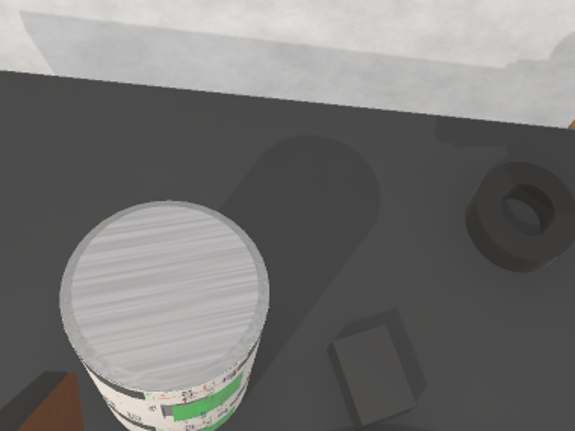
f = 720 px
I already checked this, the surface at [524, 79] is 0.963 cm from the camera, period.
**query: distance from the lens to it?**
I think there's been a mix-up: it looks like 0.963 m, not 0.963 cm.

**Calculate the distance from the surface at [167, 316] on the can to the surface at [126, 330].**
0.013 m

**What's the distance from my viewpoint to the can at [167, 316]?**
Roughly 0.234 m from the viewpoint.

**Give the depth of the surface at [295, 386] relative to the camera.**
Close to 0.35 m.

